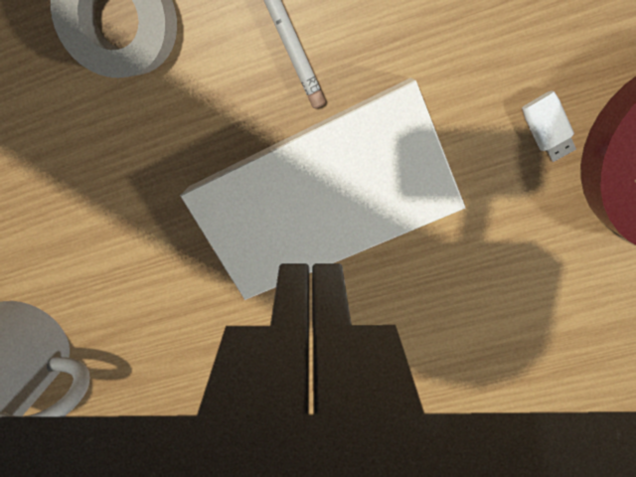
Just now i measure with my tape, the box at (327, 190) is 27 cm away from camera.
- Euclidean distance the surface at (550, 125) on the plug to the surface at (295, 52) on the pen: 15 cm
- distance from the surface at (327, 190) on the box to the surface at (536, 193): 13 cm
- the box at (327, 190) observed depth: 27 cm
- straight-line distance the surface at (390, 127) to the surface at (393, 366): 17 cm
